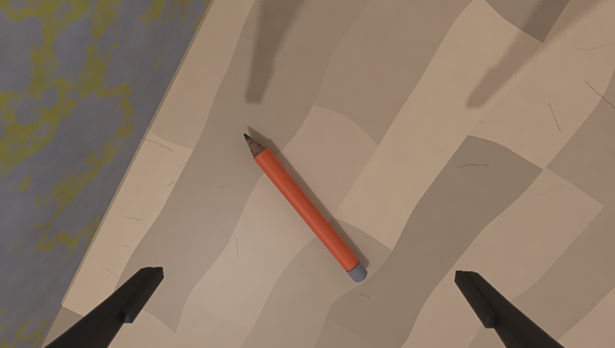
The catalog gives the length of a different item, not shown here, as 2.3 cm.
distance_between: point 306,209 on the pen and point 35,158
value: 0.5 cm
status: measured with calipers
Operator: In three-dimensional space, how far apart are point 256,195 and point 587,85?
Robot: 16.1 cm
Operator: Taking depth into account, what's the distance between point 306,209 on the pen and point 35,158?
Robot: That 0.5 cm doesn't fit this picture. I'd estimate 15.6 cm.
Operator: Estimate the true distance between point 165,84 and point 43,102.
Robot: 15 cm
